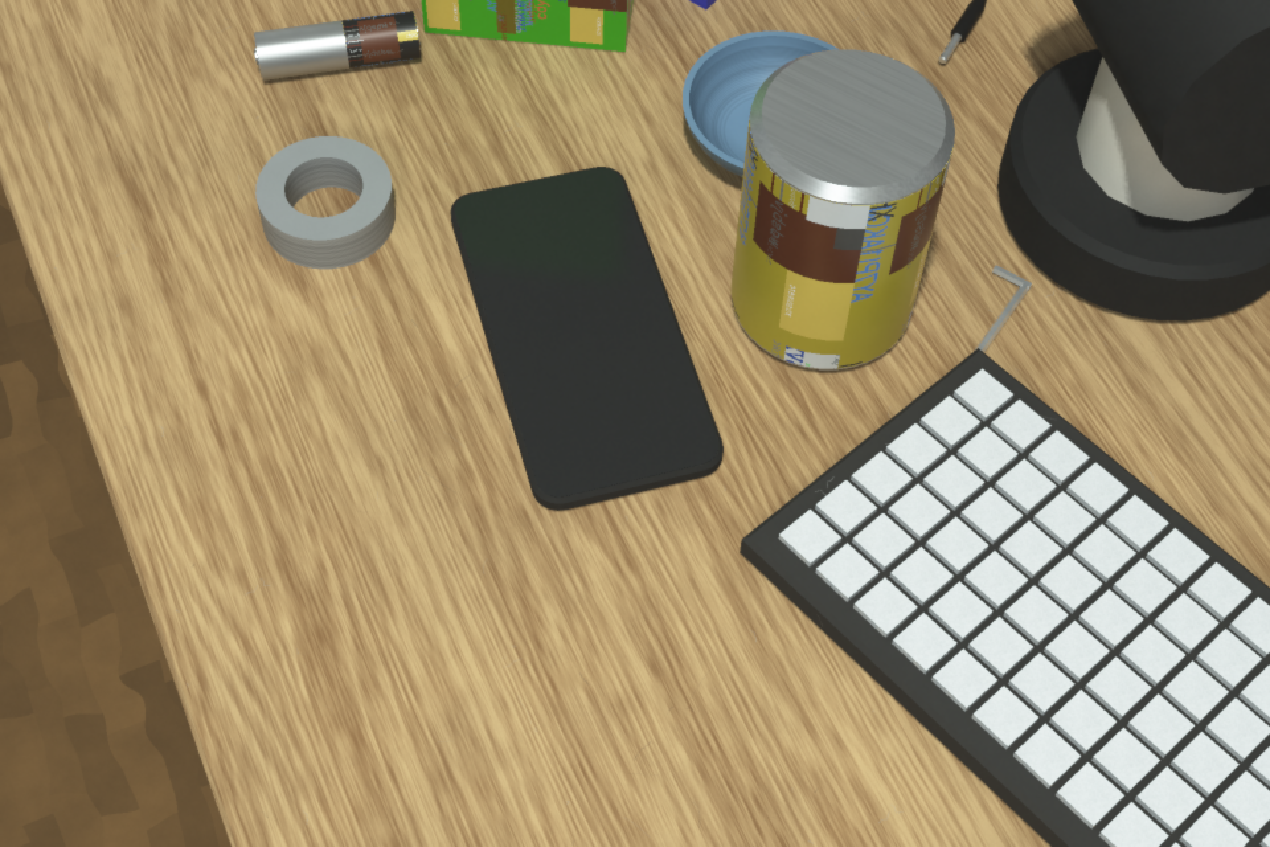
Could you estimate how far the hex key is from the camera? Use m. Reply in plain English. Close to 0.749 metres.
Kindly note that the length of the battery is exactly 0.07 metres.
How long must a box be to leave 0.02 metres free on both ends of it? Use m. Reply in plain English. Going by the figure you gave, it's 0.11 metres.
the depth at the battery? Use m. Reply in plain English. That's 0.801 metres.
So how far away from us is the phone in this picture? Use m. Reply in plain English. It's 0.731 metres away.
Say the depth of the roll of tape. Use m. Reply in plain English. Depth: 0.772 metres.
